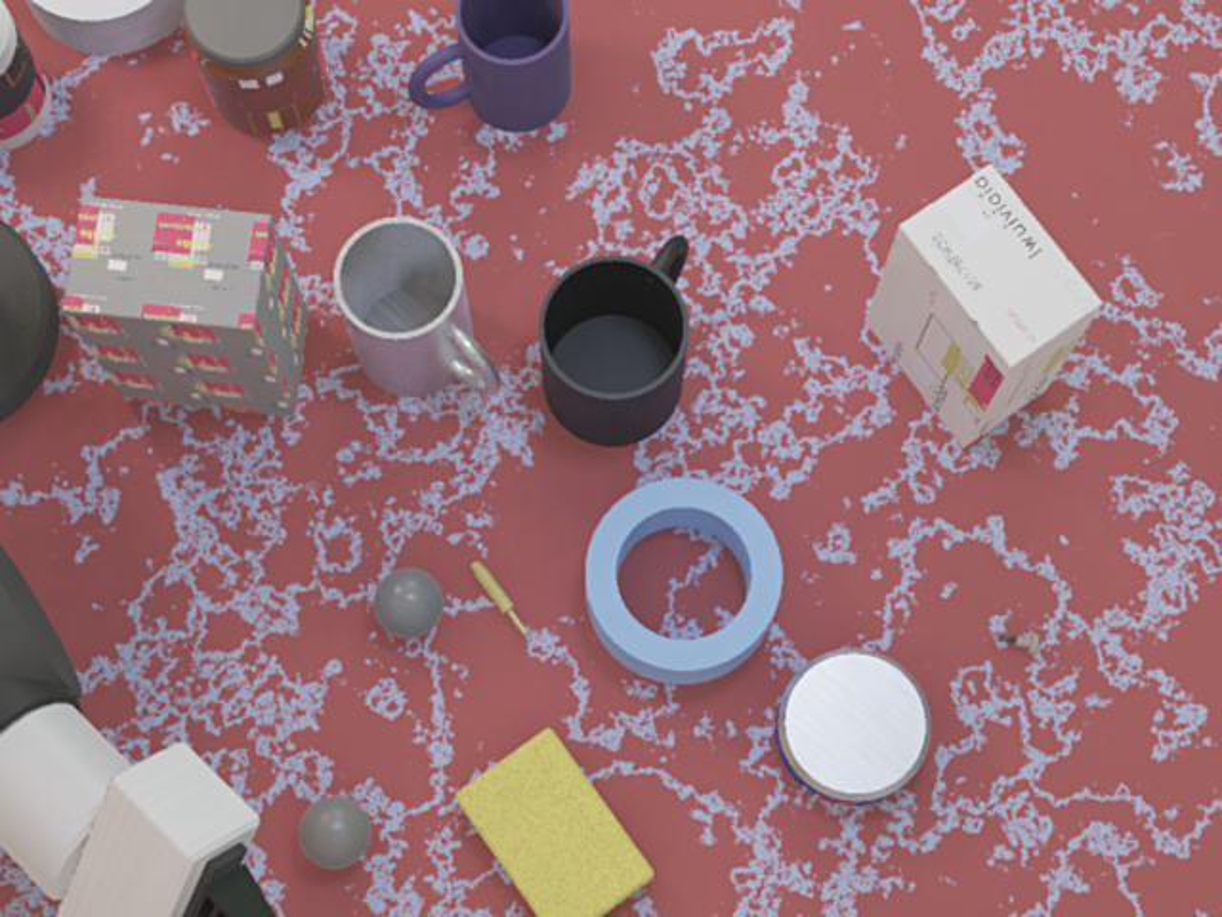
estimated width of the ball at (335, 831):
0.04 meters
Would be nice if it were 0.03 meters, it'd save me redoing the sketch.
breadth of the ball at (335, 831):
0.04 meters
